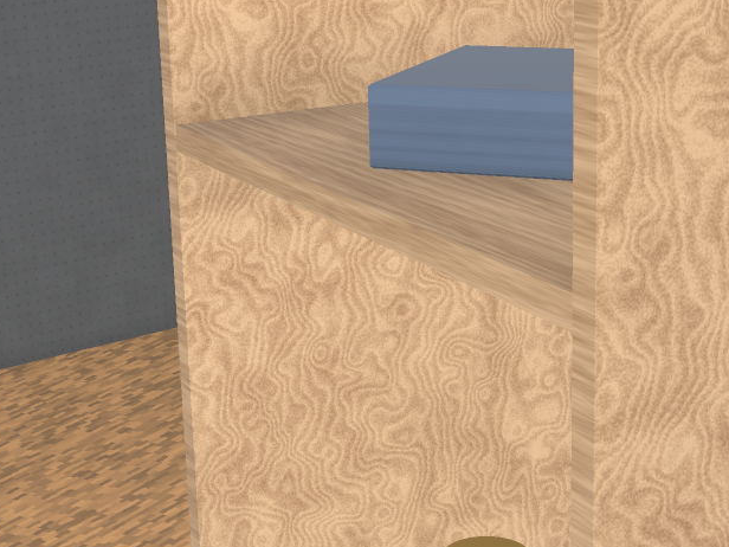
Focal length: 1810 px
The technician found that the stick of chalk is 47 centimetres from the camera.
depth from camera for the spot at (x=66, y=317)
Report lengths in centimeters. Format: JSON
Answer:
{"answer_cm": 402.8}
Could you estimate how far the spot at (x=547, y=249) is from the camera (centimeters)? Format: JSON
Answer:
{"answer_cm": 46.9}
